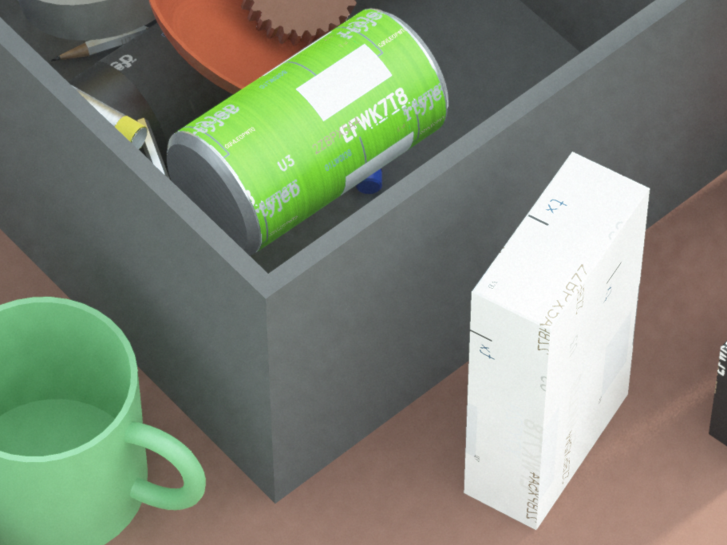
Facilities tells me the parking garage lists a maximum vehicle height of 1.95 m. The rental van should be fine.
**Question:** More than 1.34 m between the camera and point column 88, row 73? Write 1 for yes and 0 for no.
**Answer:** 1

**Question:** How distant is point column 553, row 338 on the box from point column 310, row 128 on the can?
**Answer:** 0.16 m

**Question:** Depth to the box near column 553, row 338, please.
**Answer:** 1.53 m

